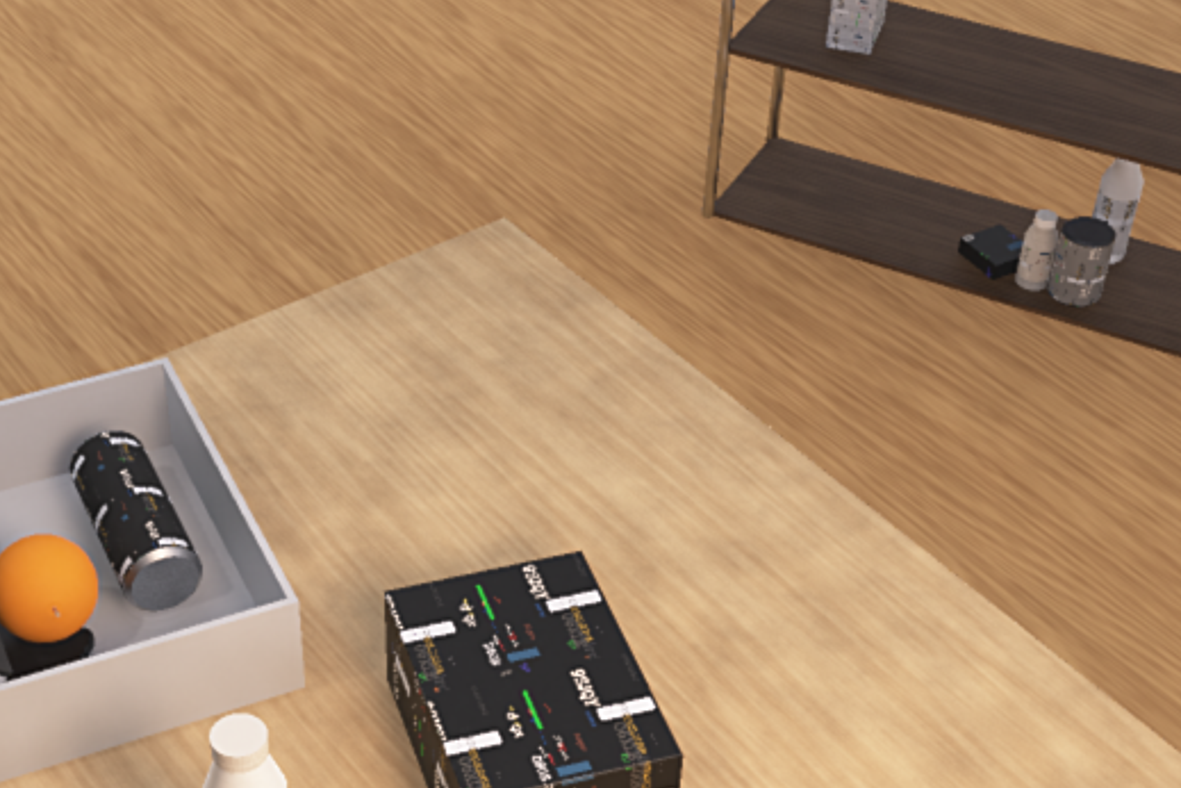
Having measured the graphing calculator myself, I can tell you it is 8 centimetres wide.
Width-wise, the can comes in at 5 centimetres.
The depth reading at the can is 133 centimetres.
